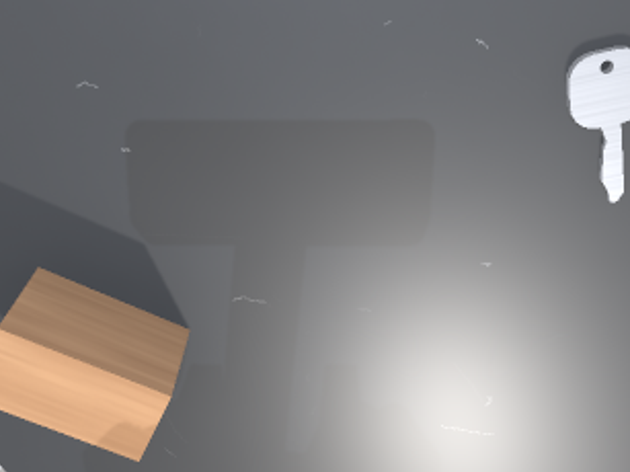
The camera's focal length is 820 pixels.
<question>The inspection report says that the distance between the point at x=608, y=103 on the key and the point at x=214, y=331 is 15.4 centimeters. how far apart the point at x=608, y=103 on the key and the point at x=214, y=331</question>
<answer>15.4 centimeters</answer>
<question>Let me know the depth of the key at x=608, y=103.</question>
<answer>About 25.7 centimeters</answer>
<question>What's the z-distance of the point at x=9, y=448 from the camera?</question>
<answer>About 32.5 centimeters</answer>
